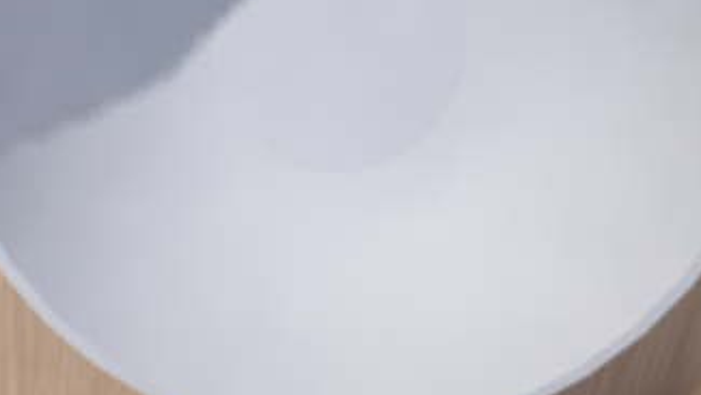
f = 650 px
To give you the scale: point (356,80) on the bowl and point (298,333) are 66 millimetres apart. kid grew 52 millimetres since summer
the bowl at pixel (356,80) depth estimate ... 169 millimetres
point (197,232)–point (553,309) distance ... 88 millimetres
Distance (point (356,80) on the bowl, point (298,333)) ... 66 millimetres
